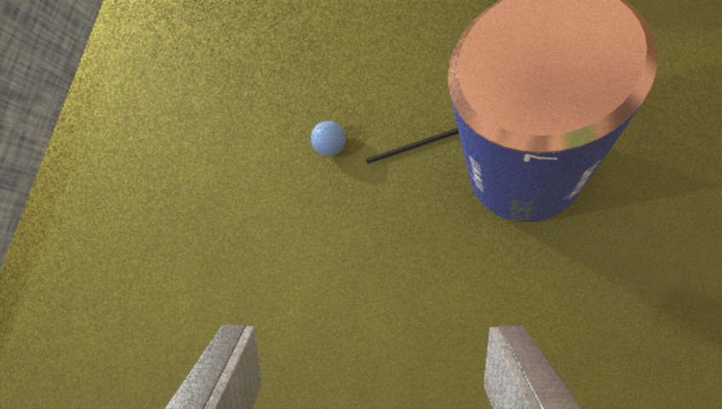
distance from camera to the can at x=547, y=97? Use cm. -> 12 cm
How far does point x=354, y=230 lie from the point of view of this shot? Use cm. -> 27 cm
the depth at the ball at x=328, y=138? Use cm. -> 27 cm
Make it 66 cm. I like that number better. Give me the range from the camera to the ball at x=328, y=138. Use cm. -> 27 cm
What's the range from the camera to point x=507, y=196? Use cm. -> 18 cm
